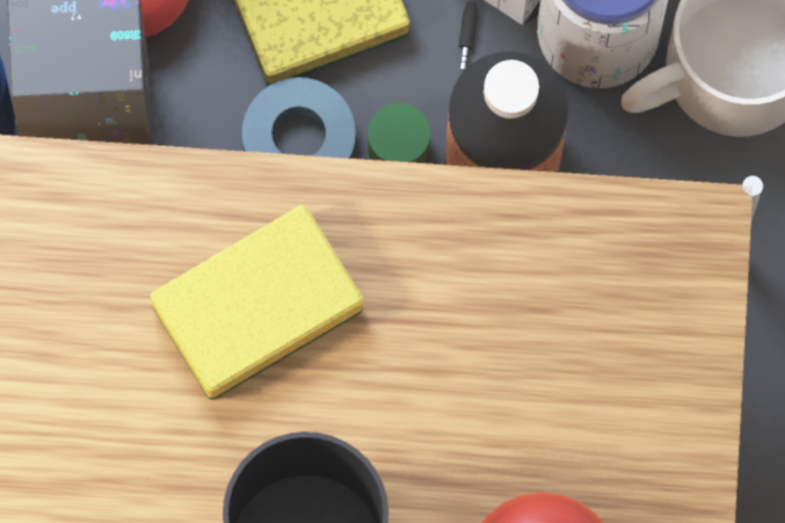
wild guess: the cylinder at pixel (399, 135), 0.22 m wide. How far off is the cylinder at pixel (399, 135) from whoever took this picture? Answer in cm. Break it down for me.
Actual size ≈ 3.6 cm
Edges: (368, 130), (429, 134)
Size in pixels = √((429 - 368)² + (134 - 130)²) = 61 px
Focal length ≈ 5480 px
Depth = focal length × actual size / size in pixels = 5480 × 3.6 / 61 = 323.4 cm
